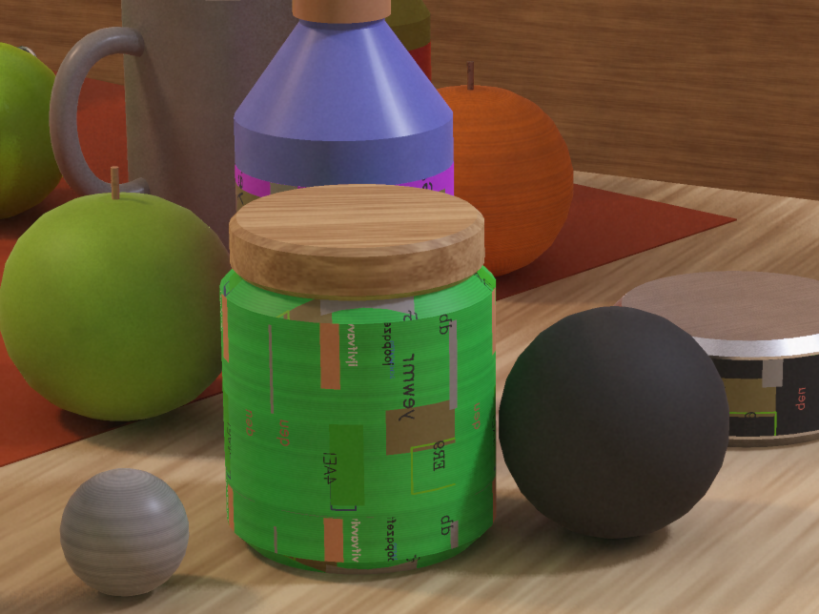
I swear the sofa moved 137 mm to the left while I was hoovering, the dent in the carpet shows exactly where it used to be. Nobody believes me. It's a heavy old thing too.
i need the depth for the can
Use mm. 999 mm
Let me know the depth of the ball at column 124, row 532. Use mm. 871 mm
